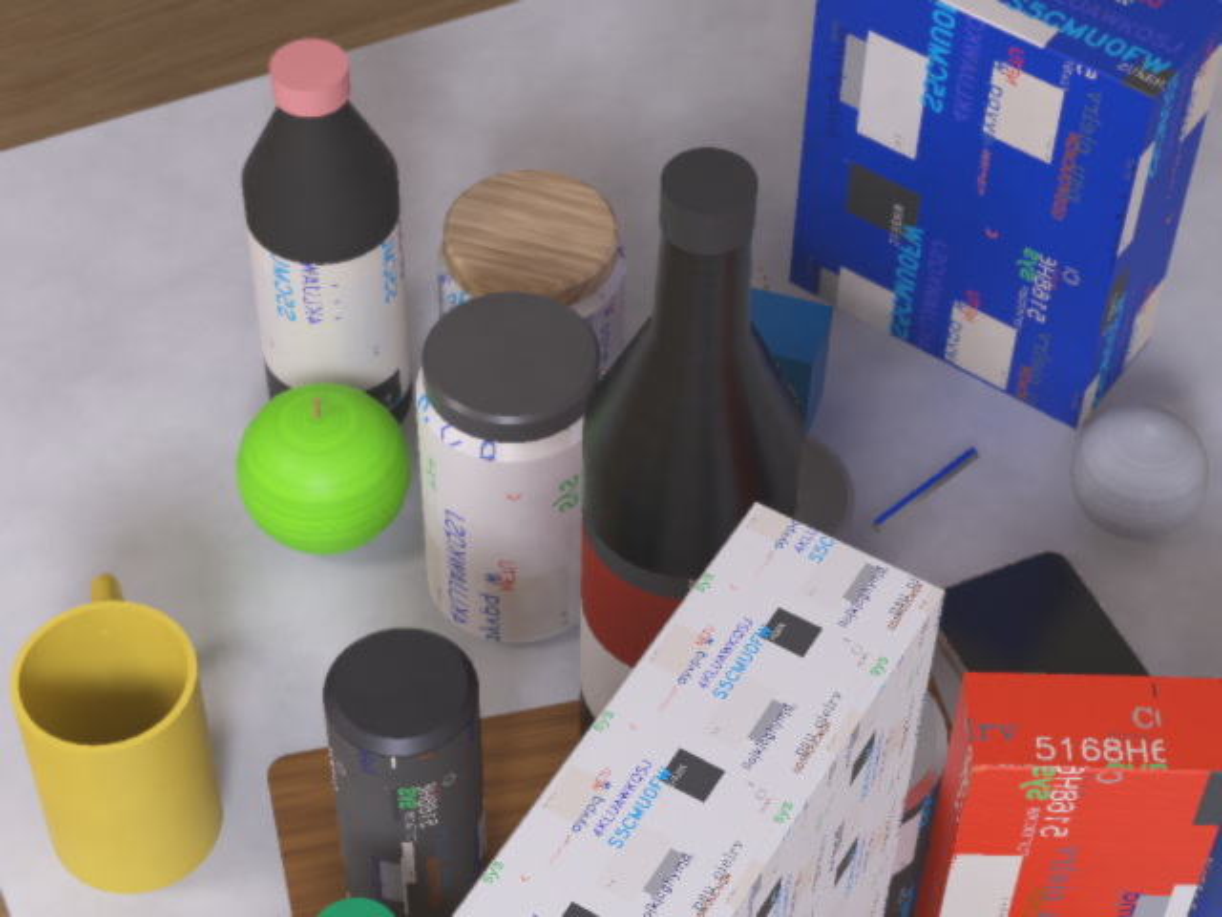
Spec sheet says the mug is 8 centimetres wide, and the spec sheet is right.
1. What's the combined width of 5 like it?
40 centimetres
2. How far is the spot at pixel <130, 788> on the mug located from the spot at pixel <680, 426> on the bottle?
31 centimetres
